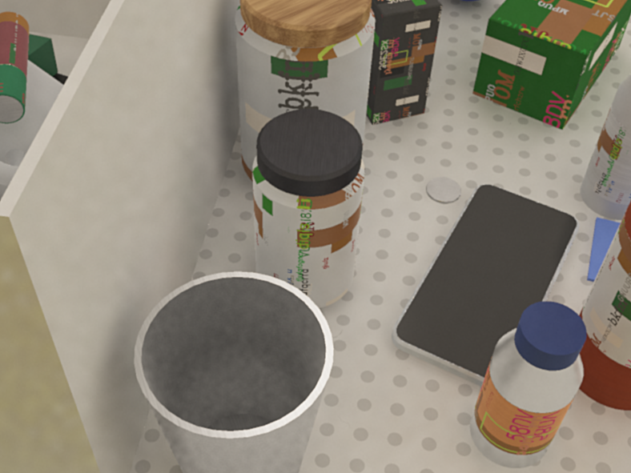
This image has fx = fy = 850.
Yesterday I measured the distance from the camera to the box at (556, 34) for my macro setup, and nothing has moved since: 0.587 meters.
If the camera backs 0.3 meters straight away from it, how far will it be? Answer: 0.887 meters
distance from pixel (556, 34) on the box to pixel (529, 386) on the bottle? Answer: 0.293 meters
